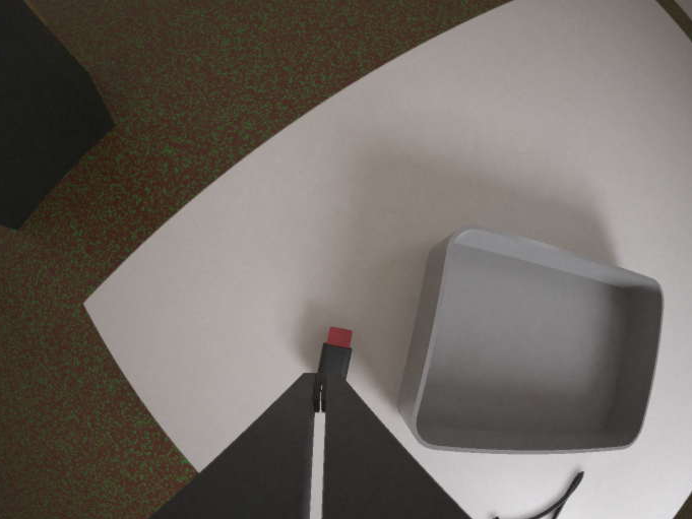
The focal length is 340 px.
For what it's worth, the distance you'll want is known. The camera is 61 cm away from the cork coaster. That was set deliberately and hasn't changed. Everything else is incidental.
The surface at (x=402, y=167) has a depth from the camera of 29.5 cm.
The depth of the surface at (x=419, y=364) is 23.2 cm.
